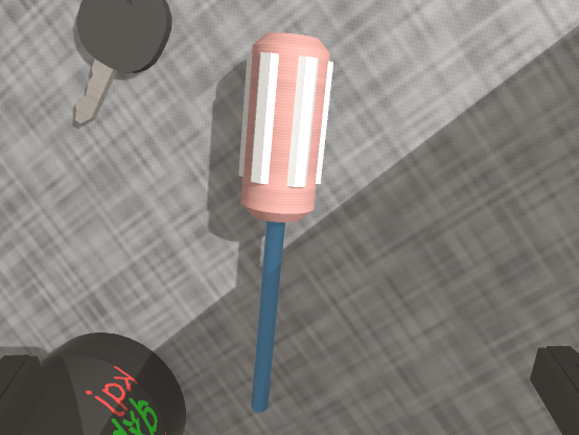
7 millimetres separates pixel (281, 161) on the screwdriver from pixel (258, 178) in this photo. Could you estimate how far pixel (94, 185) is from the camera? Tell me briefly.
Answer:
The distance between the lens and pixel (94, 185) is 152 millimetres.
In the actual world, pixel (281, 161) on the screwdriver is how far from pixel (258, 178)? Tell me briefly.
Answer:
Straight-line distance, pixel (281, 161) on the screwdriver to pixel (258, 178): 7 millimetres.
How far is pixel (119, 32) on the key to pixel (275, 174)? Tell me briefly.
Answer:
The vector from pixel (119, 32) on the key to pixel (275, 174) has a length of 61 millimetres.
